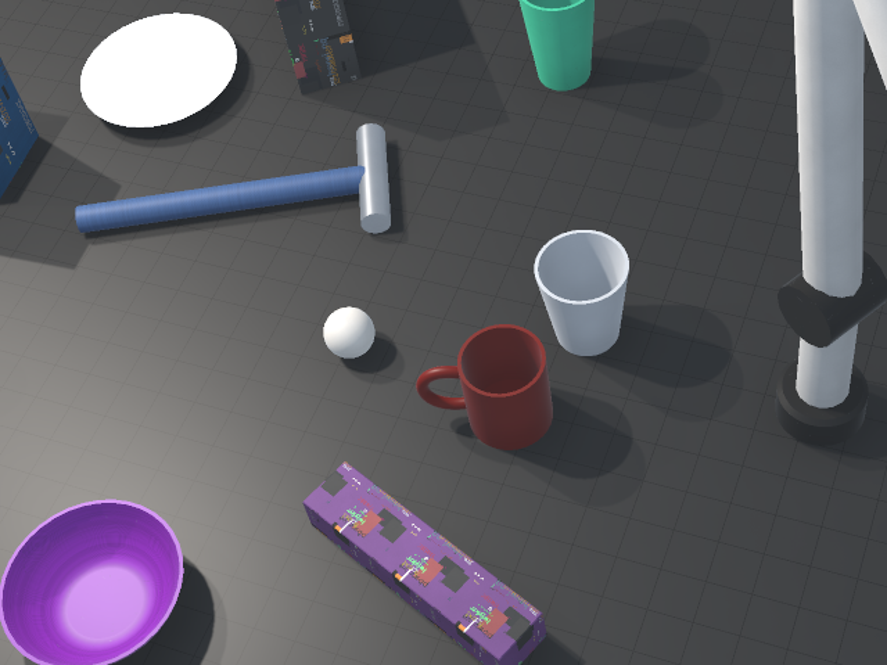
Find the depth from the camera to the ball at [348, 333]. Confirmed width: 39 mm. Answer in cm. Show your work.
Physical size = 3.9 cm, as given
Edges: (323, 333), (373, 333)
Size in pixels = 373 − 323 = 50 px
Focal length ≈ 1560 px
Depth = focal length × physical size / size in pixels = 1560 × 3.9 / 50 = 121.7 cm
